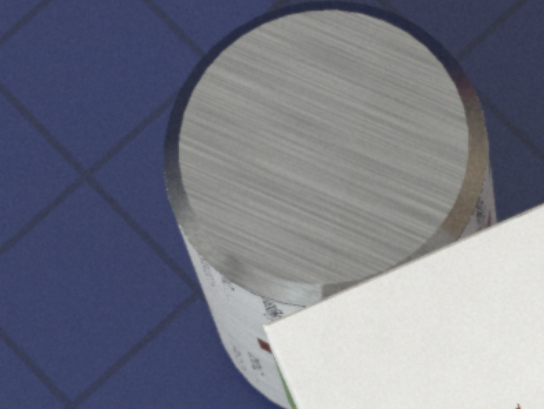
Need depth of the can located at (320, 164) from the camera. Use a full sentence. Along the camera's viewing axis, the can located at (320, 164) is 0.805 m out.
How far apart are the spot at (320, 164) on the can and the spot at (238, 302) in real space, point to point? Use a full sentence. Measured point to point, the spot at (320, 164) on the can and the spot at (238, 302) are 0.038 m apart.
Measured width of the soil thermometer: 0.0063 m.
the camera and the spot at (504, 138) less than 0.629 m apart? no
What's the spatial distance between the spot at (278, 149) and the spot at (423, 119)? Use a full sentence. The vector from the spot at (278, 149) to the spot at (423, 119) has a length of 0.033 m.
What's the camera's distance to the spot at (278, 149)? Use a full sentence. The distance between the lens and the spot at (278, 149) is 0.807 m.
